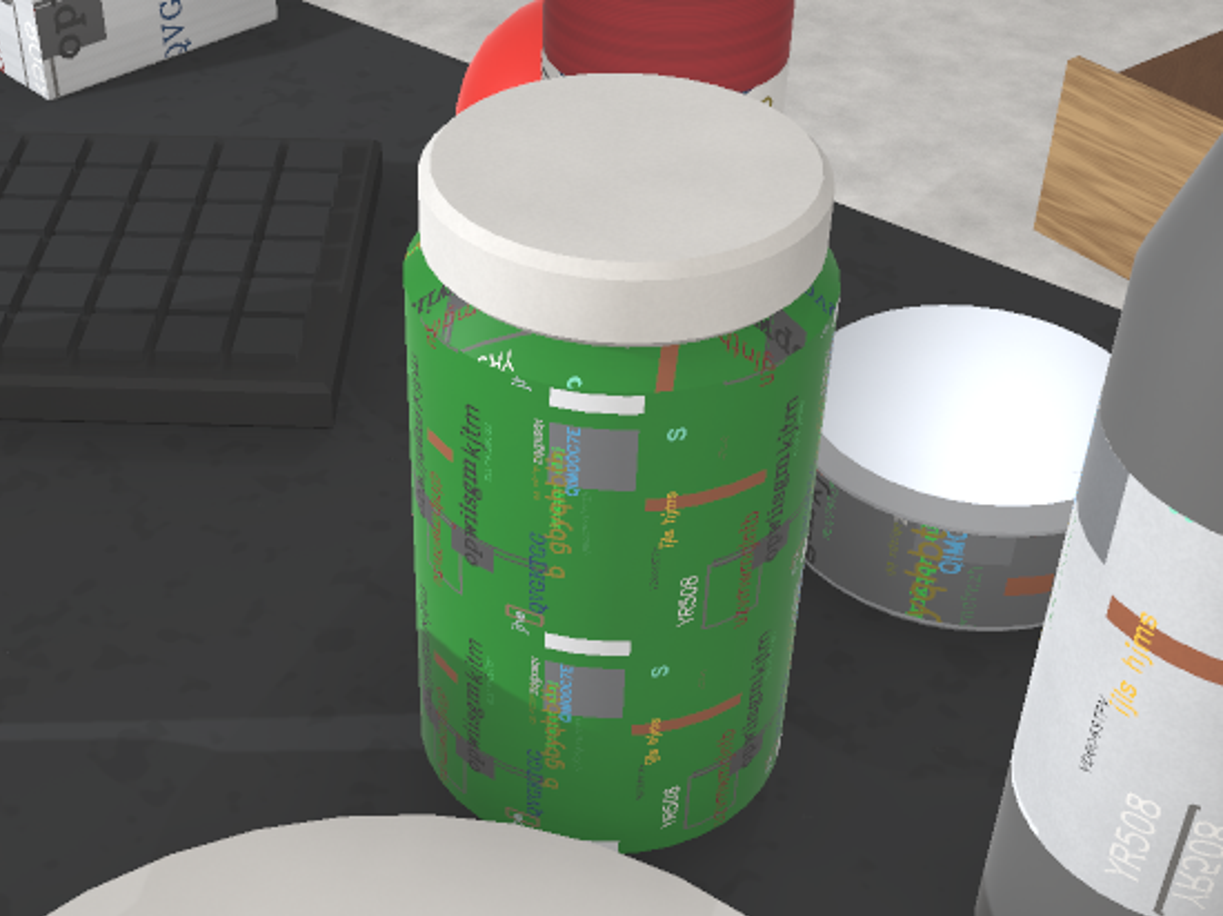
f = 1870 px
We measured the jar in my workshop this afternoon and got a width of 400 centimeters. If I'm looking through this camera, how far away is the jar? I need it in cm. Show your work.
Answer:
400 centimeters can't be right, so I'll go by the picture.
Physical size ≈ 6.9 cm
Opposite edges: (410, 433), (813, 487)
Apparent size = √((813 − 410)² + (487 − 433)²) = 407 px
Distance from the camera = focal length × physical size / apparent size = 1870 × 6.9 / 407 = 31.7 cm
